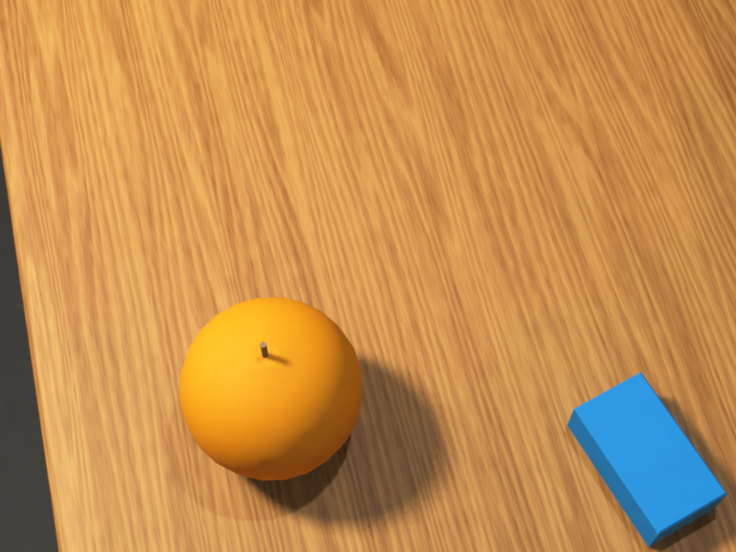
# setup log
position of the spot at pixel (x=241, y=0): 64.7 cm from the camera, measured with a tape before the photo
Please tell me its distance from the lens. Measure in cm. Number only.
64.7

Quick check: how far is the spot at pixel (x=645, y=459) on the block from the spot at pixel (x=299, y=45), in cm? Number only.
27.3

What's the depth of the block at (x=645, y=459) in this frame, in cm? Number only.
51.2

